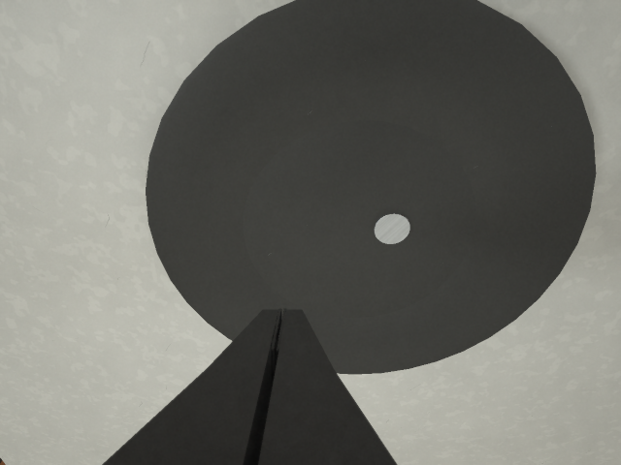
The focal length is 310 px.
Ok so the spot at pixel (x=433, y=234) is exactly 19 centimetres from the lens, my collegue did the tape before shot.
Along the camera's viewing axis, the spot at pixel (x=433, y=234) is 19 centimetres out.
